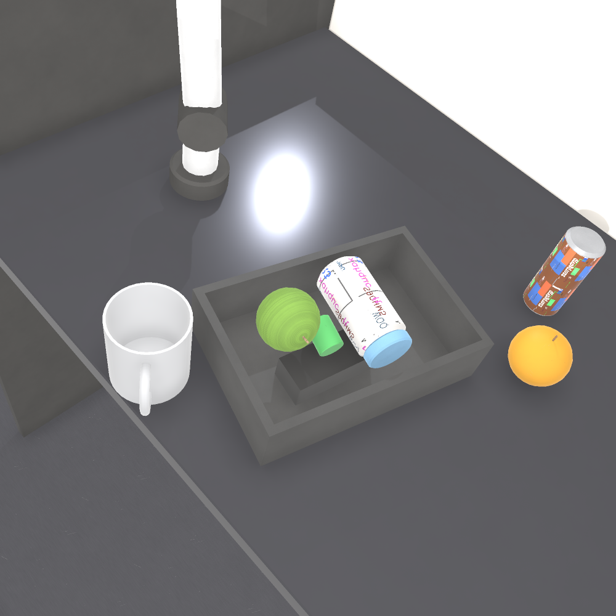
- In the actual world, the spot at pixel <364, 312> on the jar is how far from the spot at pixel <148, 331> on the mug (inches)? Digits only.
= 10.1
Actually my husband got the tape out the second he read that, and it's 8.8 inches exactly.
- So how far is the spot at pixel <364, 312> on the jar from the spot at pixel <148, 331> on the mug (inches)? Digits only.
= 8.8
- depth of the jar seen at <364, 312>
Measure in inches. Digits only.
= 26.2
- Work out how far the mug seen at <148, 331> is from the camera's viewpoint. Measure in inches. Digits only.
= 27.2
